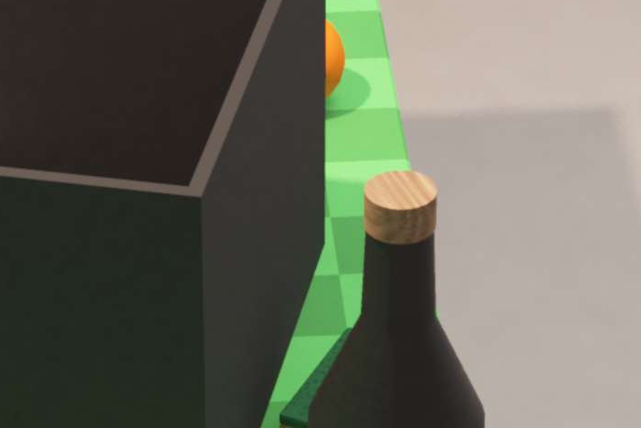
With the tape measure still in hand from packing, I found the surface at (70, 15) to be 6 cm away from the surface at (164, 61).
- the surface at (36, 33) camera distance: 204 cm.
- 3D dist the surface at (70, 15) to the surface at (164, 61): 6 cm.
